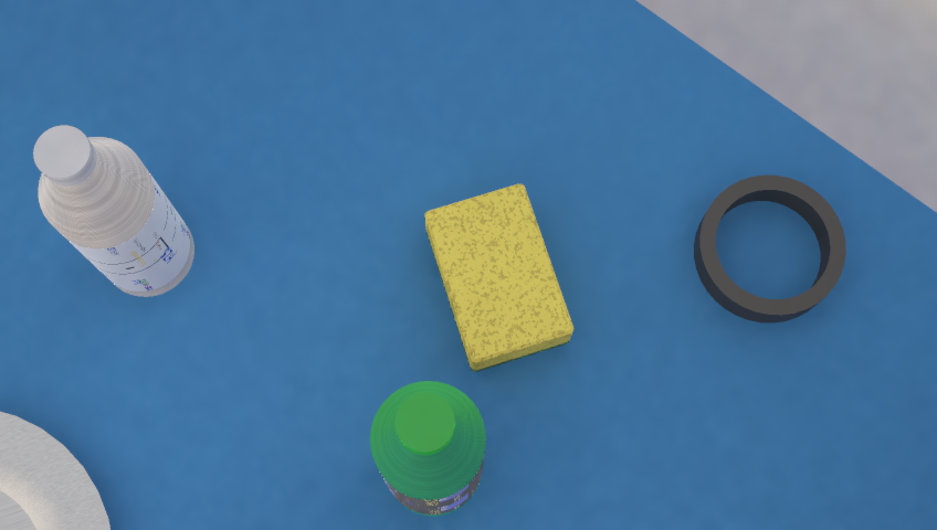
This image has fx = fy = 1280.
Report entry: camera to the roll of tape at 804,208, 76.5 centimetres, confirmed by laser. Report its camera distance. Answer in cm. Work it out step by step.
Distance ≈ 76.5 cm (from the question)
So the depth is 76.5 cm.
